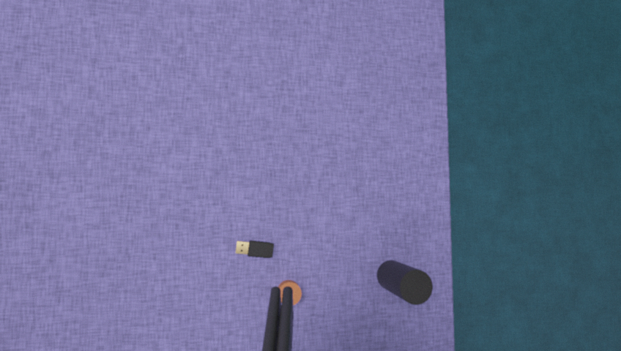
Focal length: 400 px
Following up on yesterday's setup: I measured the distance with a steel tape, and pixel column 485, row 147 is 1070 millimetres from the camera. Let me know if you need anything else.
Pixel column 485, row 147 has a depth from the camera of 1070 millimetres.
